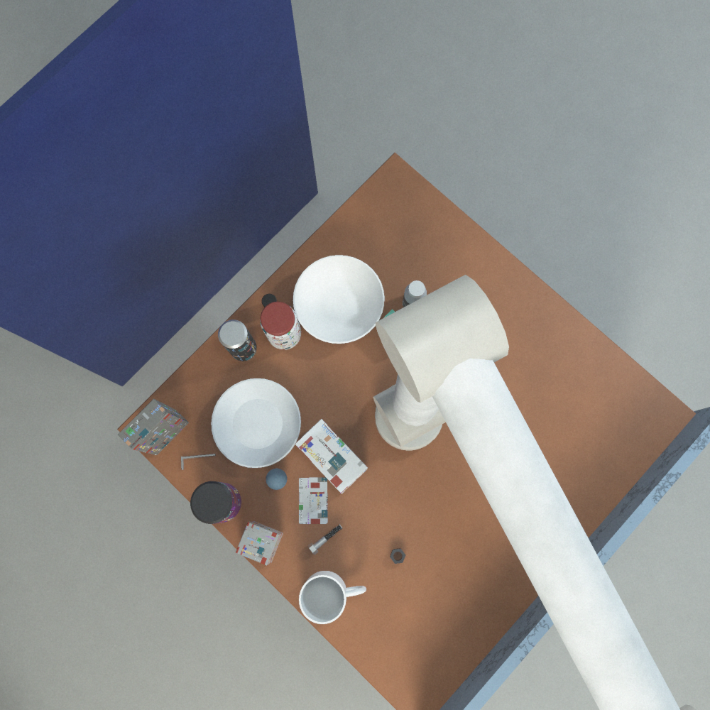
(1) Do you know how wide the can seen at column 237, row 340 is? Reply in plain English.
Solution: The can seen at column 237, row 340: about 0.05 m.
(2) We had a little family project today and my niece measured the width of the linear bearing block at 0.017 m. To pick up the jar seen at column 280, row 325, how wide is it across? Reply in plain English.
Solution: Around 0.06 m across.
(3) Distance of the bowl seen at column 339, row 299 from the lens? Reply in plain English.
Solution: 1.51 m, roughly.
